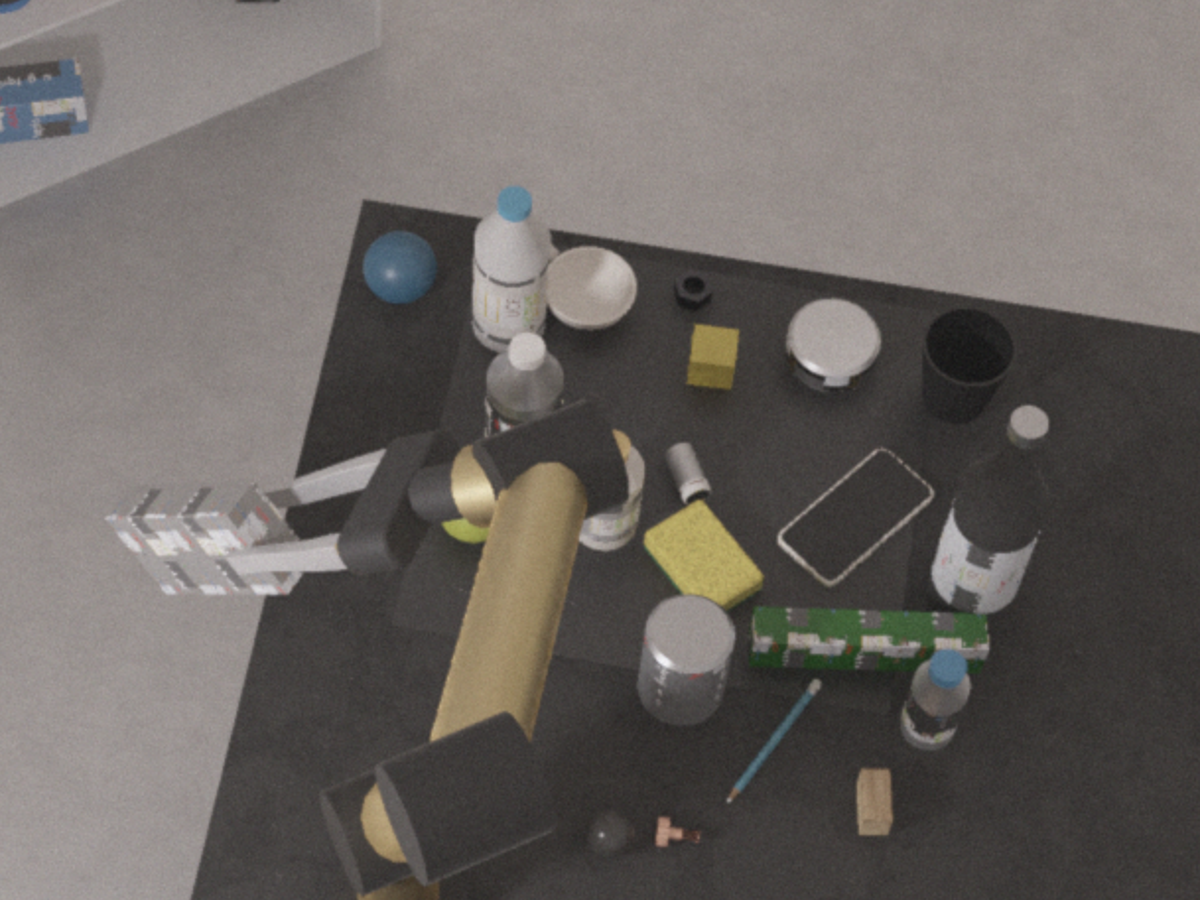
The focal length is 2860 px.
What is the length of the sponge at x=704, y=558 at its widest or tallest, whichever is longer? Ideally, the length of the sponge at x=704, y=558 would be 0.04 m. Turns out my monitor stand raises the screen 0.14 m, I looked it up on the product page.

About 0.1 m

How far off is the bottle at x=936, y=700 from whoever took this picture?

About 2.37 m

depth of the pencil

About 2.43 m

